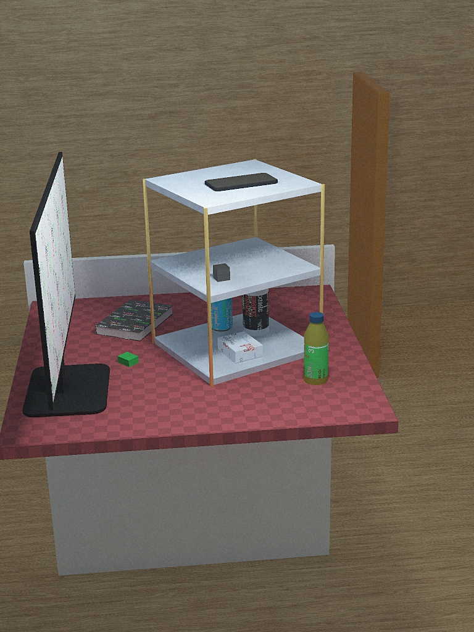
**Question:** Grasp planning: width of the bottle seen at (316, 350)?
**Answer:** 5 centimeters.

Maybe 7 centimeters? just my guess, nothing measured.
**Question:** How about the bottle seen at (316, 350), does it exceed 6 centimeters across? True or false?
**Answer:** False.

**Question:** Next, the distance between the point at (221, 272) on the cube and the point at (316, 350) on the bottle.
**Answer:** 26 centimeters.

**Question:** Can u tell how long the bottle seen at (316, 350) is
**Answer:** 16 centimeters.

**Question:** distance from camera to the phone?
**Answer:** 213 centimeters.

